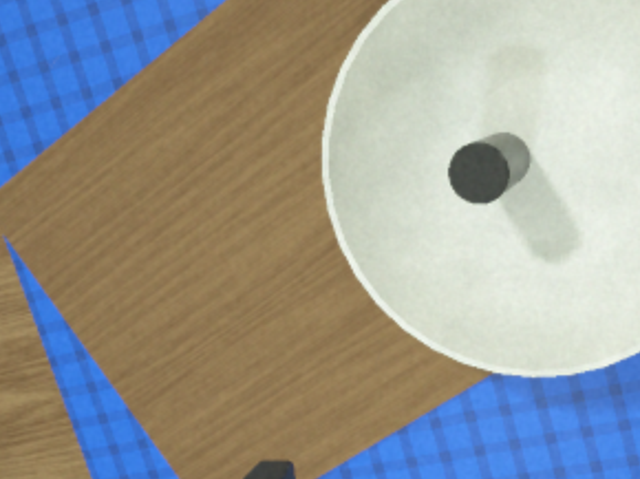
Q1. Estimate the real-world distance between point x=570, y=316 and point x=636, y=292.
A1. 3.3 cm

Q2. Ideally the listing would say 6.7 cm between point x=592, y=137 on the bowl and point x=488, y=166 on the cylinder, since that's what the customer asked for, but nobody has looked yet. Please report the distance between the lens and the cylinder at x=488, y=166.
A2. 34.1 cm

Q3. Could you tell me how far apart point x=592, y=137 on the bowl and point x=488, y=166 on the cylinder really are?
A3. 7.3 cm

